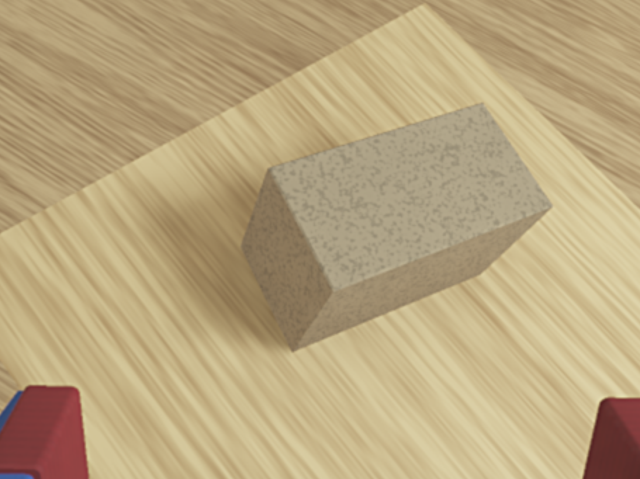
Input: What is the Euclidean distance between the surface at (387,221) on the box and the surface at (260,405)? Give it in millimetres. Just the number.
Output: 100
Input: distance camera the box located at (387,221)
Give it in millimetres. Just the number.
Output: 295
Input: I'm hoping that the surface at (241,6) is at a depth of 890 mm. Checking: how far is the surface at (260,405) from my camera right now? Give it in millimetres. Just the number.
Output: 323
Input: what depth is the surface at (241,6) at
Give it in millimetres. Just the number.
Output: 428
